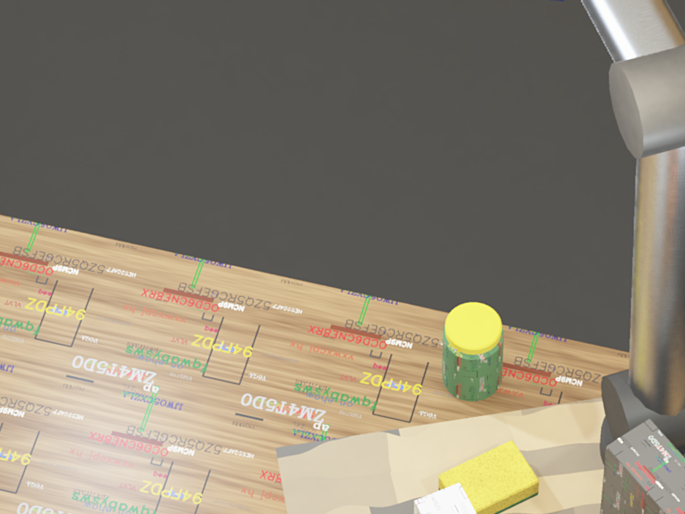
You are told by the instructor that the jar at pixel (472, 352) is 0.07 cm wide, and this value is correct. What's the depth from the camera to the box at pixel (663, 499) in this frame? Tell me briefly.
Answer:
The camera is 4.01m from the box at pixel (663, 499).
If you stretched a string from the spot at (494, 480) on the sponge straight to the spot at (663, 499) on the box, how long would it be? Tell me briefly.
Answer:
They're about 0.29m apart.
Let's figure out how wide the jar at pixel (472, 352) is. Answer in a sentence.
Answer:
Roughly 0.07m. The 0.07 cm figure must have the wrong number or unit.
